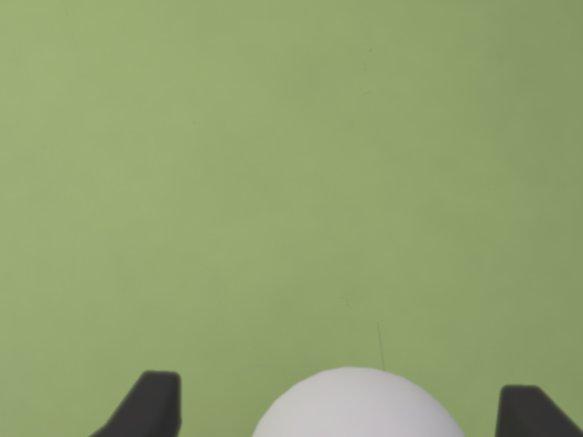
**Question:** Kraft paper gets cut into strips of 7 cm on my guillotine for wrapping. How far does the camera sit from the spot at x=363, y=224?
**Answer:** Seen from the camera, the spot at x=363, y=224 lies at a depth of 24.2 cm.

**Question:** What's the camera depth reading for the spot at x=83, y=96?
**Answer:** The depth of the spot at x=83, y=96 is 23.5 cm.

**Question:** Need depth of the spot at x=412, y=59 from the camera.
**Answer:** Relative to the camera, the spot at x=412, y=59 sits at a depth of 28.6 cm.

